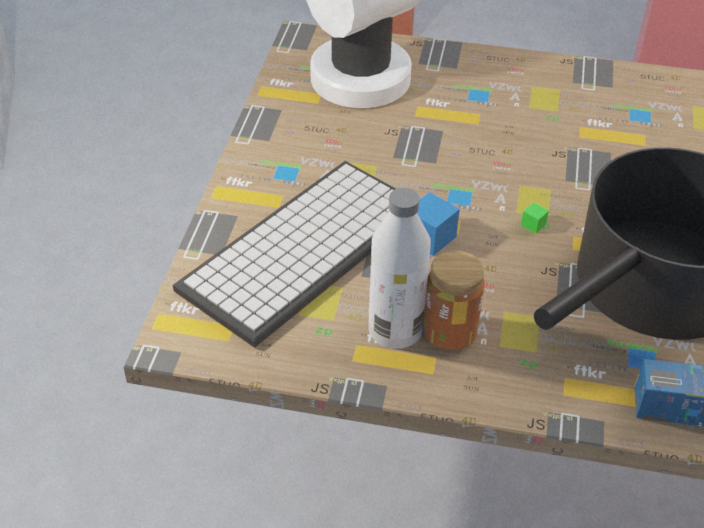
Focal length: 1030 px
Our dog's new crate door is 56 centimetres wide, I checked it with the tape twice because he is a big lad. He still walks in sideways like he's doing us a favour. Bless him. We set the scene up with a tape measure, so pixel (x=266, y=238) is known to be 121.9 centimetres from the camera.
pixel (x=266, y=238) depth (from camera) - 121.9 centimetres
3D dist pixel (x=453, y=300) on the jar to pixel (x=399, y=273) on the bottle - 6.7 centimetres
